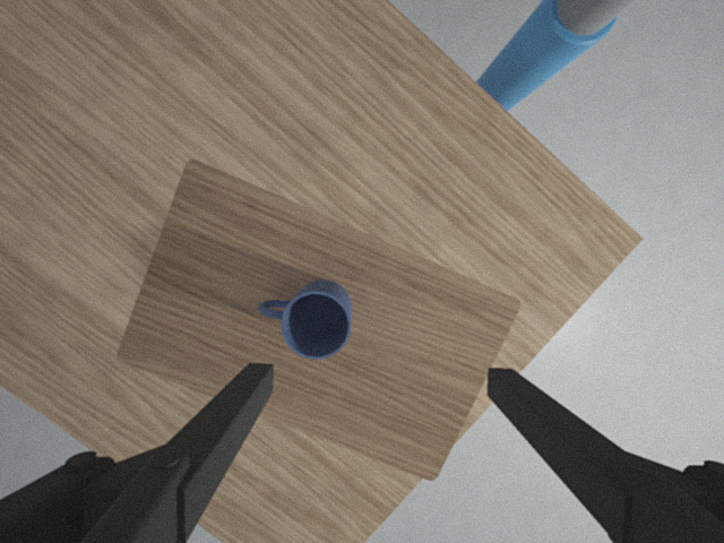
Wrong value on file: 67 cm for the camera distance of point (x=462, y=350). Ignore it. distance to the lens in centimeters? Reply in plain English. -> Maybe 50.1 cm.
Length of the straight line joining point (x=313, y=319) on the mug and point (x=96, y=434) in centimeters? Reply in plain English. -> It's about 36.1 cm.
